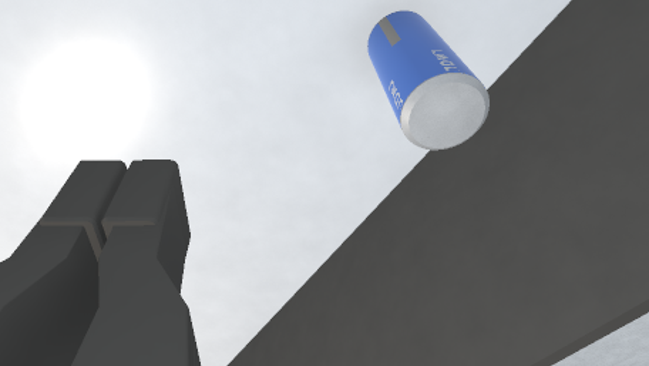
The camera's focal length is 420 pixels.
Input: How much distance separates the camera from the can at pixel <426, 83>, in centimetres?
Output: Maybe 25 centimeters.
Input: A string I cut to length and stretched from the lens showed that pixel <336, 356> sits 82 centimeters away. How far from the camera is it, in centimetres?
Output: I'll go with the given 82 centimeters.
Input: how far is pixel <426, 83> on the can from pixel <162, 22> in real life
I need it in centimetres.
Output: 22 centimeters
